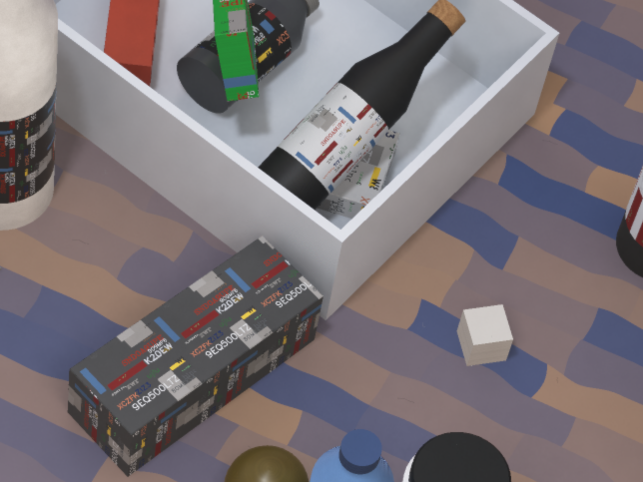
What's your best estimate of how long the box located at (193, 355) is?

approximately 21 cm

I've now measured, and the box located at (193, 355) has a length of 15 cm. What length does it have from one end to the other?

15 cm

